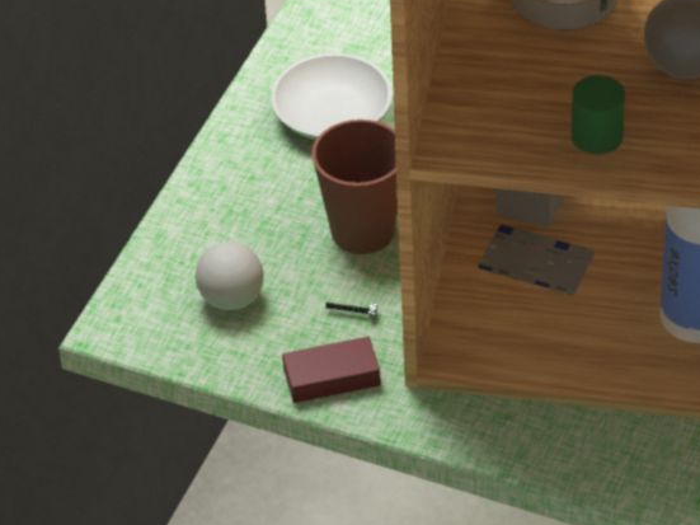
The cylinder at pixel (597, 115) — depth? 2.03 m
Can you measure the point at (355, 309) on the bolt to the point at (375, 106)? 0.24 m
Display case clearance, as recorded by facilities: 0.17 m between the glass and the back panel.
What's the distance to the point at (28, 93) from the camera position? 2.65 m
